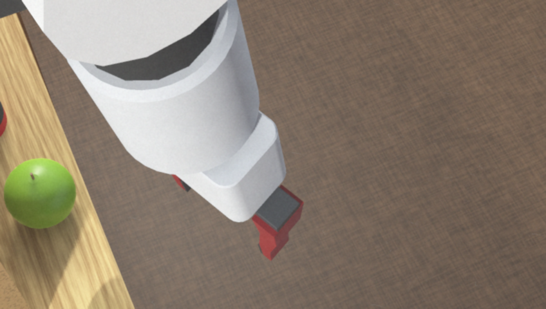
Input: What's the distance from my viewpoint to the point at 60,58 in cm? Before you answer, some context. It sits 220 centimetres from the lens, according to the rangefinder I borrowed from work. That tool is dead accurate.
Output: 220 centimetres
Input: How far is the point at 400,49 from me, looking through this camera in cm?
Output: 223 centimetres
